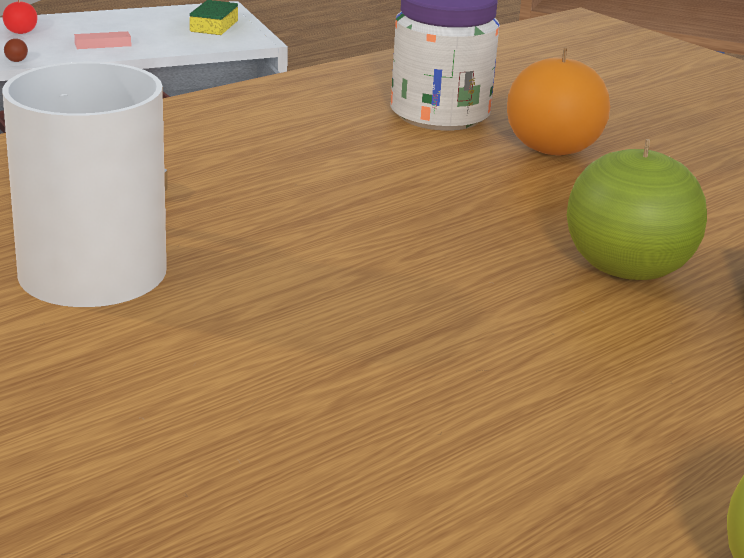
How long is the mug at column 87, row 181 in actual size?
13.7cm.
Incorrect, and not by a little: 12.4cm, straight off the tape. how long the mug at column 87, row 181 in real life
12.4cm.
